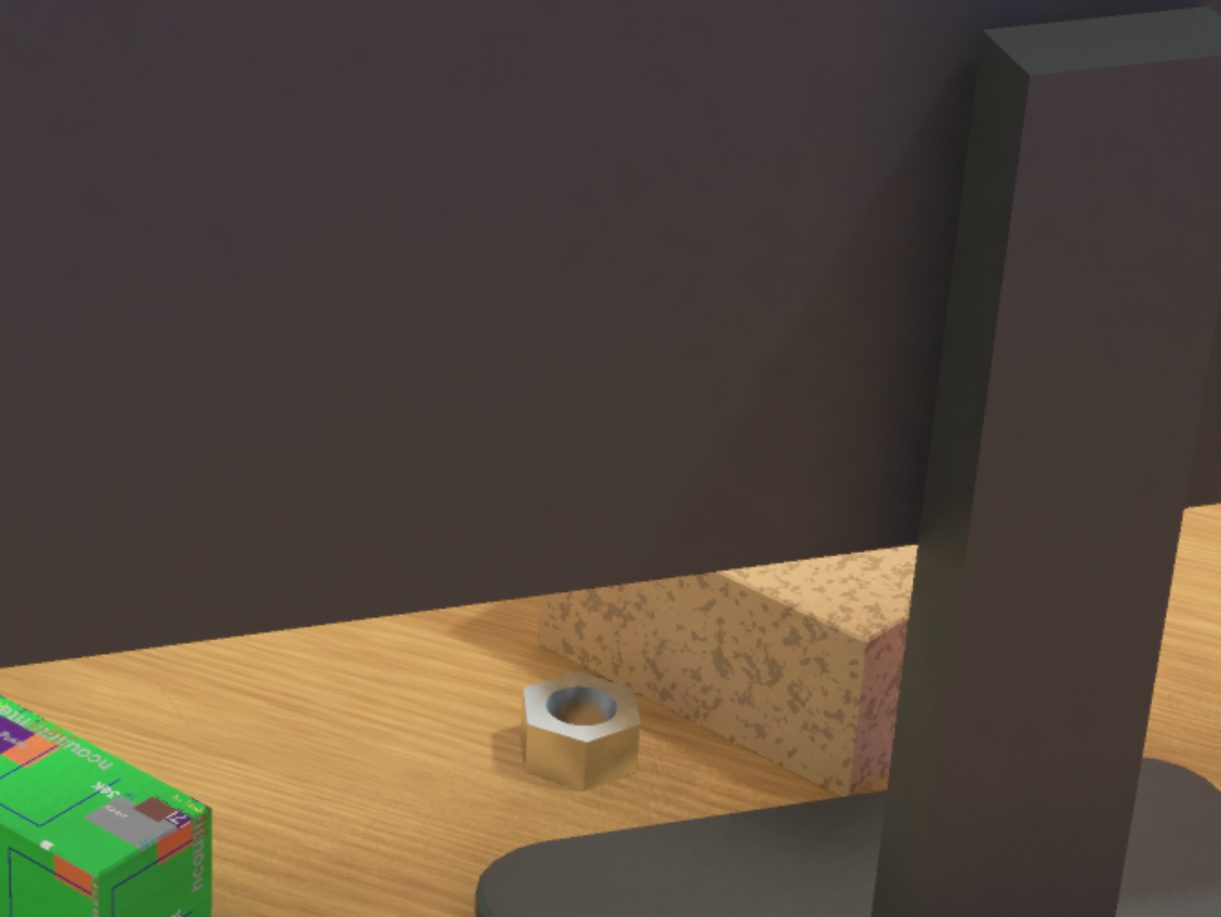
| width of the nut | 3.3 centimeters. |
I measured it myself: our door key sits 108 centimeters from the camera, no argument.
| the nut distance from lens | 110.6 centimeters. |
